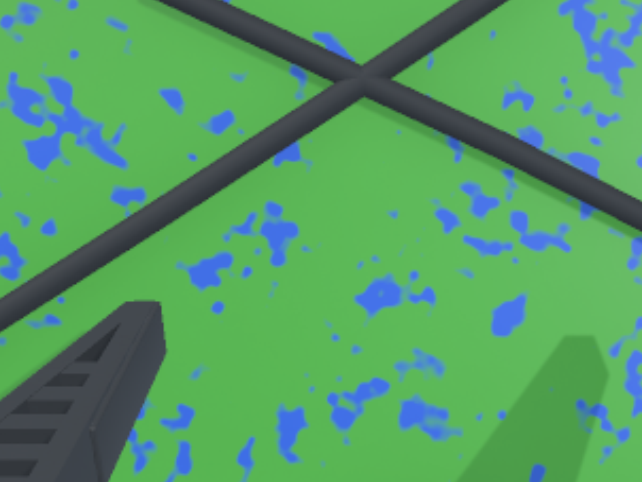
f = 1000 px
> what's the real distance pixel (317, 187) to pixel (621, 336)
2.4 in.
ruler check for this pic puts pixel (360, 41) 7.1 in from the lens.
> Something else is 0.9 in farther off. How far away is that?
8 in.
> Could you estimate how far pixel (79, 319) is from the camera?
7 in.
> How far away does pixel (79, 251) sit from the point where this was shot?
6.9 in.
